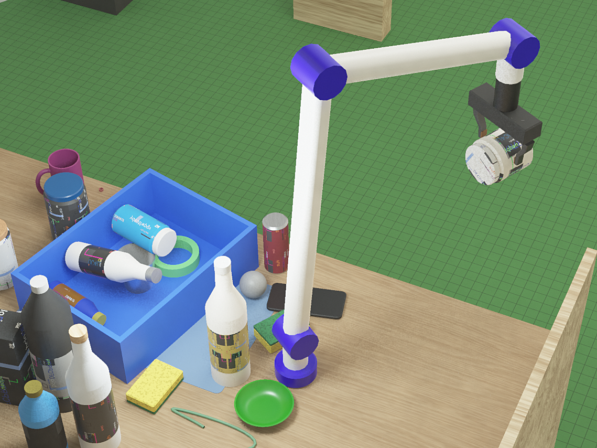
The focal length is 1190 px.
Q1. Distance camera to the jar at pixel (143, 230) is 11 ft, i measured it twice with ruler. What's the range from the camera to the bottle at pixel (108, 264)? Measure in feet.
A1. 10.7

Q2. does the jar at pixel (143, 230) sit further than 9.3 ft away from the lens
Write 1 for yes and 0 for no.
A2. 1

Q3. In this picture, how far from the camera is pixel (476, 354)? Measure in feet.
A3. 10.7

